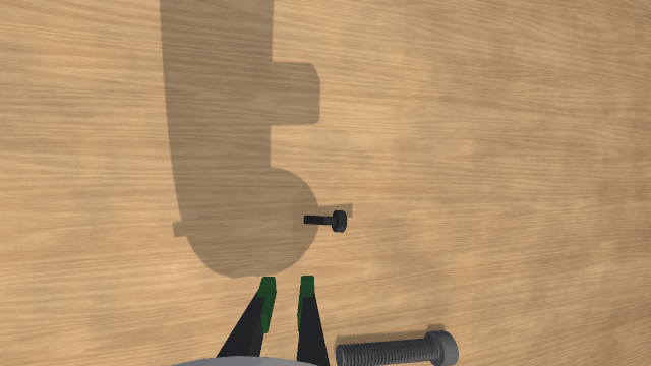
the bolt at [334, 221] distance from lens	8.9 inches
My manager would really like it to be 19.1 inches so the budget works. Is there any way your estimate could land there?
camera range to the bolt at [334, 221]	8.9 inches
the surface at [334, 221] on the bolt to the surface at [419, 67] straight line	6.5 inches
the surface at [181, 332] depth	8.4 inches
